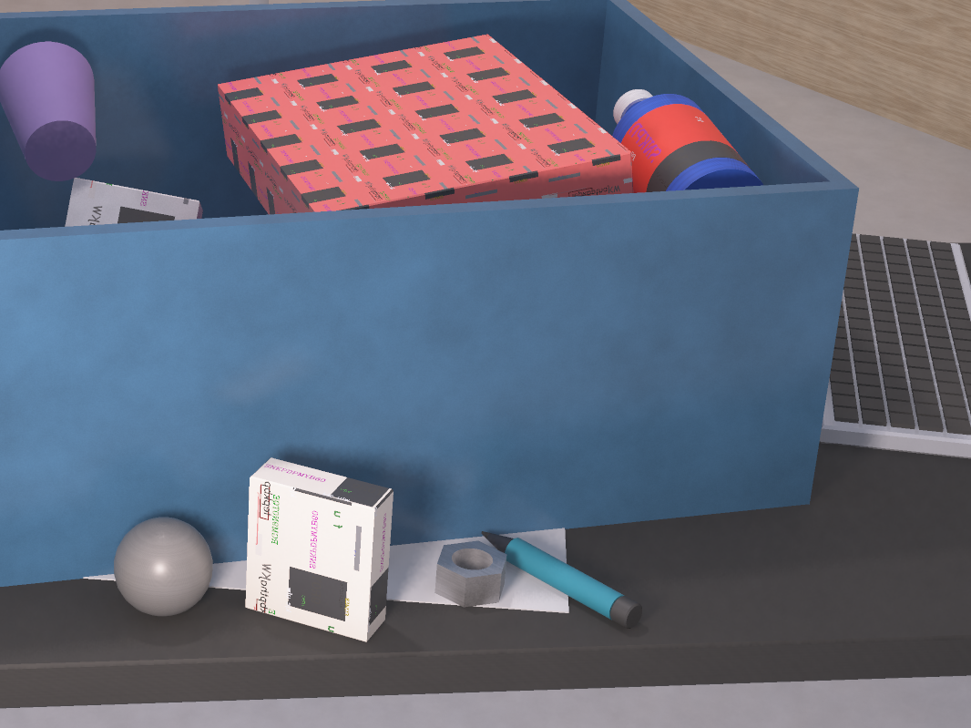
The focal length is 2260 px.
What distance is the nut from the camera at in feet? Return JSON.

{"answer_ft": 4.4}

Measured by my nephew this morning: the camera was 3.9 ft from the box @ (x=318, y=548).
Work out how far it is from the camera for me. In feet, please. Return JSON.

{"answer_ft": 3.9}

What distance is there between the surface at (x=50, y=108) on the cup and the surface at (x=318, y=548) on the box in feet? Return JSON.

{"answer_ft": 1.2}

